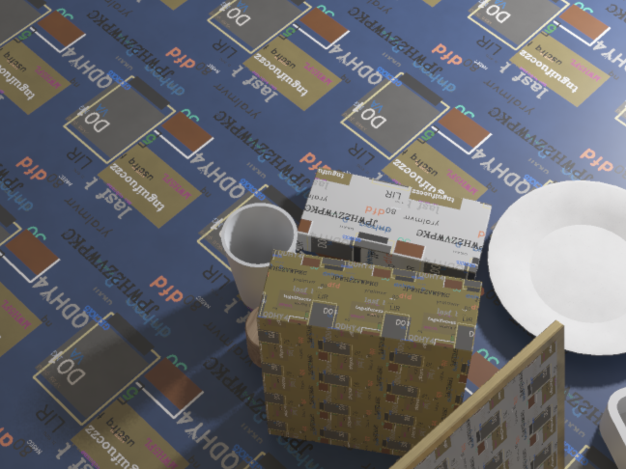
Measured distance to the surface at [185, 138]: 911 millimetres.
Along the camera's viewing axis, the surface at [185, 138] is 911 millimetres out.
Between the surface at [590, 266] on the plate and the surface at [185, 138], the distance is 298 millimetres.
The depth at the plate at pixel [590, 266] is 846 millimetres.
